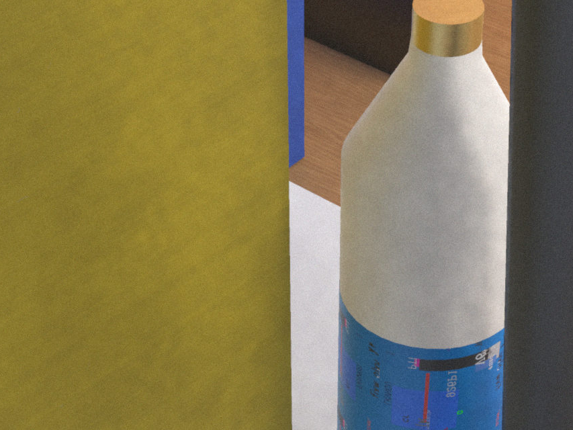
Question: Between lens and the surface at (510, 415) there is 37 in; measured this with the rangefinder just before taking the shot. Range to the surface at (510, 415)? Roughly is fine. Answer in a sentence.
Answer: The camera is 37 in from the surface at (510, 415).

